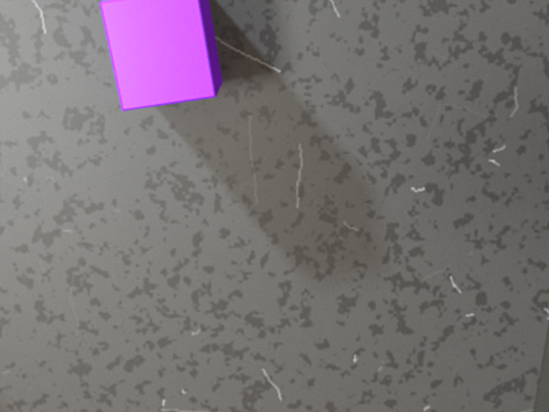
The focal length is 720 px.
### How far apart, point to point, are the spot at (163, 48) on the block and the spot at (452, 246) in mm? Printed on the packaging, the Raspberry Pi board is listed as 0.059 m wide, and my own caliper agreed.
140 mm

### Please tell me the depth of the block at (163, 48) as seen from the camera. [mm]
221 mm

